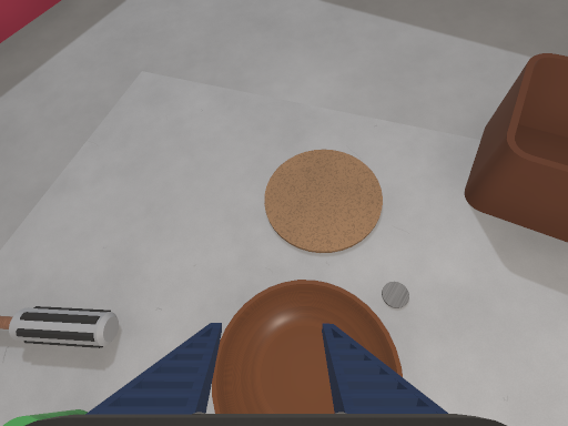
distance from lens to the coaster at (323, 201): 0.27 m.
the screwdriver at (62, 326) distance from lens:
0.222 m.
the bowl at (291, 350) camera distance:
0.22 m.
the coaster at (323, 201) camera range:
0.27 m.
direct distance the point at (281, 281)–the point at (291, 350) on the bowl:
0.05 m.
